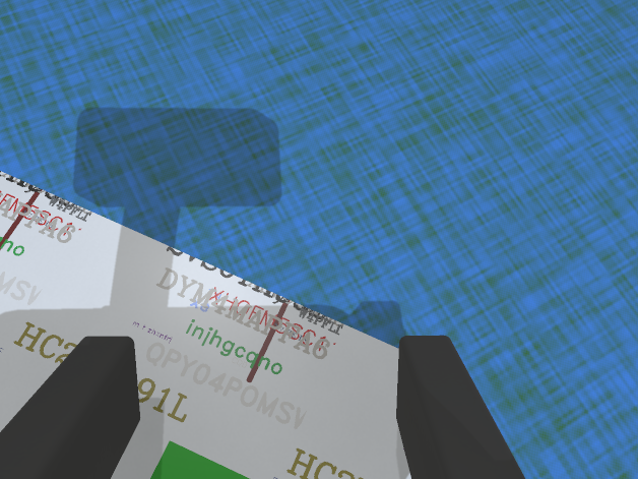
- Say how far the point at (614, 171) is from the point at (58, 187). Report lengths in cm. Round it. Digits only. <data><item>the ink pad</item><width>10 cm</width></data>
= 18
